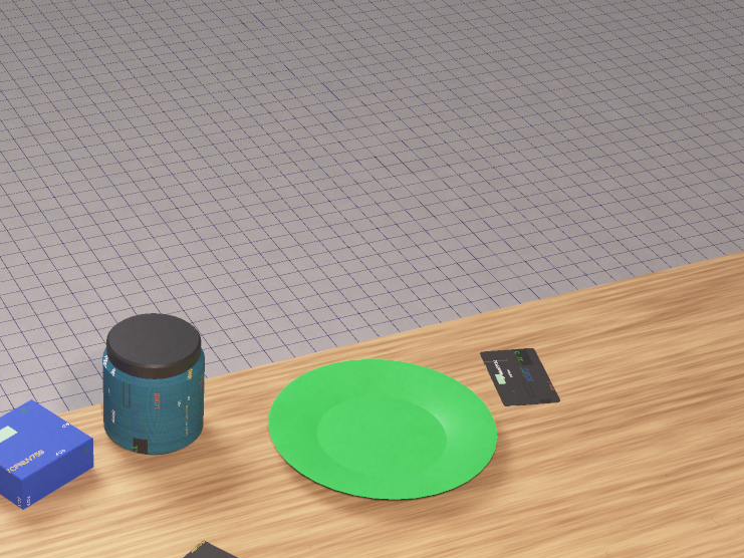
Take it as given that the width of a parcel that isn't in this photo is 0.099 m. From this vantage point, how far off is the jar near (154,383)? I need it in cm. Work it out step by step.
Real span ≈ 8.5 cm
Edge pixels: (103, 383), (203, 383)
Span in the image = 203 - 103 = 100 px
Focal length ≈ 1870 px
Depth = focal length * real span / span in the image = 1870 * 8.5 / 100 = 158.9 cm
